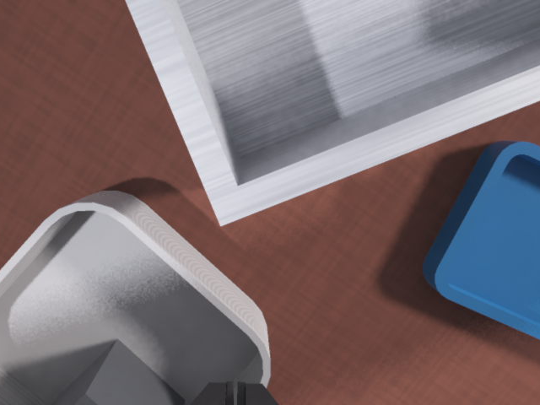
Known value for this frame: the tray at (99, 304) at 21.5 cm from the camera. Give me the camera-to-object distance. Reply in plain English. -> It's 21.5 cm away.
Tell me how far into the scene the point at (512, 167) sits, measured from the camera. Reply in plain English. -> The camera is 21.4 cm from the point at (512, 167).
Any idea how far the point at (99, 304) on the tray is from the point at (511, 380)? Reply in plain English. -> It comes to 20.8 cm.
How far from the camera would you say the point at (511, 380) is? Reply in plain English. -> The depth is 23.7 cm.
